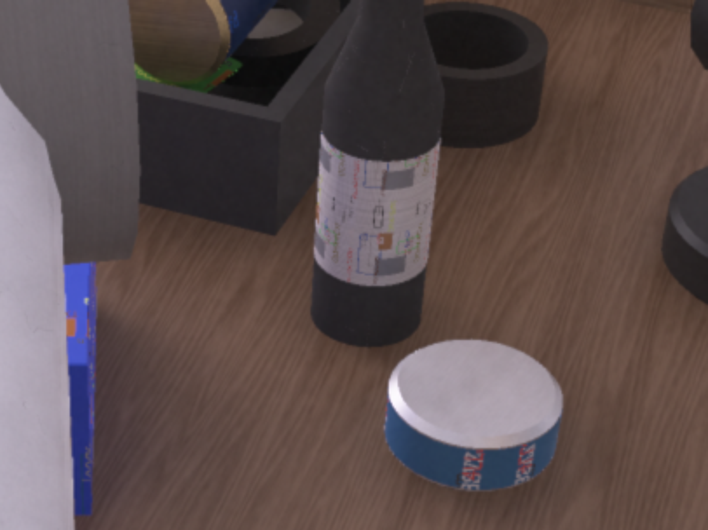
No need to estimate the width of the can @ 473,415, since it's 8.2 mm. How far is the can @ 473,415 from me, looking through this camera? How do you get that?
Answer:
8.2 mm can't be right, so I'll go by the picture.
Physical span ≈ 8.2 cm
Edge pixels: (388, 407), (558, 424)
Span in the image = √((558 - 388)² + (424 - 407)²) = 171 px
Focal length ≈ 1950 px
Depth = focal length · physical span / span in the image = 1950 · 8.2 / 171 = 93.5 cm
